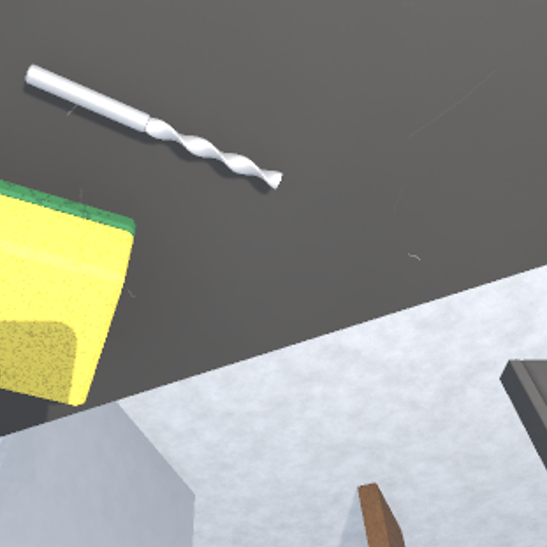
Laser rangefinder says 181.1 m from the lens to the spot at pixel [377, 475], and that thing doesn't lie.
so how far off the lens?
About 181.1 cm, going by the photo. Is 181.1 m a typo?
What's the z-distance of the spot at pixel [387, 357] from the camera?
151.5 cm
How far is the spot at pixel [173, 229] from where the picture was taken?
18.1 cm
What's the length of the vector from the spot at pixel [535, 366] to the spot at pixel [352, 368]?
146.7 cm
